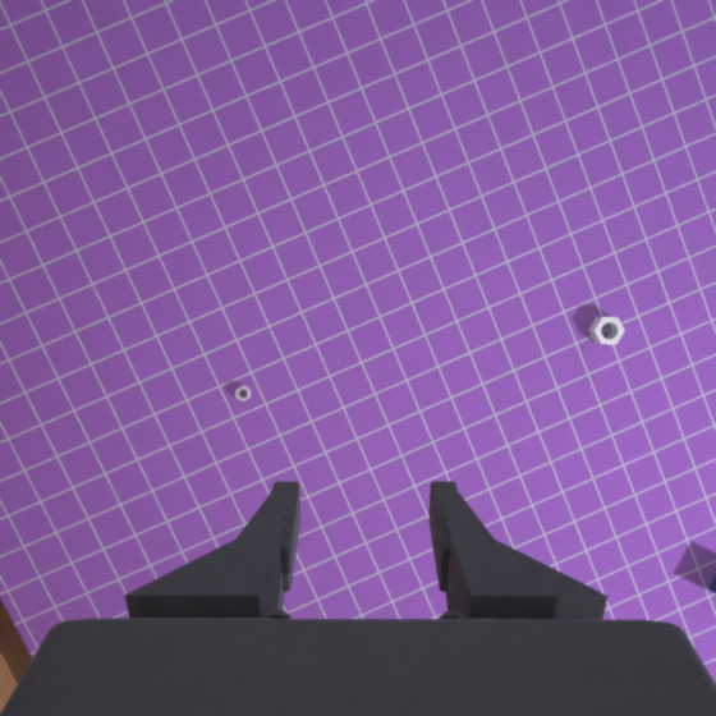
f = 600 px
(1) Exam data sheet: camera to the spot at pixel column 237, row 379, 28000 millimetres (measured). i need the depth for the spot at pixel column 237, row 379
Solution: It looks closer to 423 millimetres, so I'd double-check that 28000 millimetres.
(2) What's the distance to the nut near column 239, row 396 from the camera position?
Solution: about 419 millimetres
